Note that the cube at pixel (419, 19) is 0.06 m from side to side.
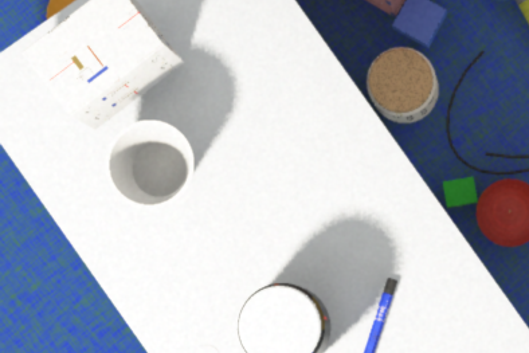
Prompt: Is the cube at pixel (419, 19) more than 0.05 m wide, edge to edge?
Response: yes

